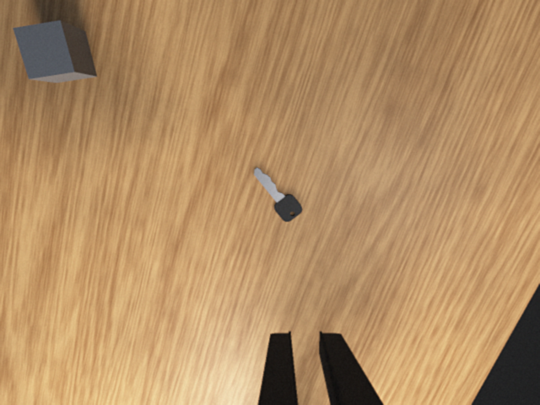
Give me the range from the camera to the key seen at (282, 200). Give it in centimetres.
I'd estimate 27.9 centimetres.
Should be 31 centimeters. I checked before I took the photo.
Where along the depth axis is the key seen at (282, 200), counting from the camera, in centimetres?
No need to estimate: it's 31 centimetres.
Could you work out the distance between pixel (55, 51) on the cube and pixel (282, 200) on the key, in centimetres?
Straight line: 20.8 centimetres.
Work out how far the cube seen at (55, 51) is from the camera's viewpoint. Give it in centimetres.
24.7 centimetres.
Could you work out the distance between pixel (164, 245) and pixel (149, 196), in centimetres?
I get 4.9 centimetres.
